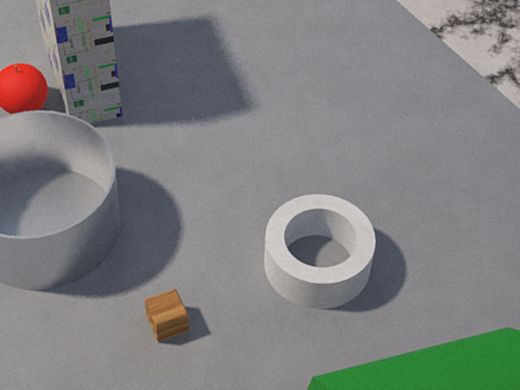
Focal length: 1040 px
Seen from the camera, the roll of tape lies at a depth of 44 inches.
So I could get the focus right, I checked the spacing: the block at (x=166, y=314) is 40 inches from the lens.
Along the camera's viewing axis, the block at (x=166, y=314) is 40 inches out.
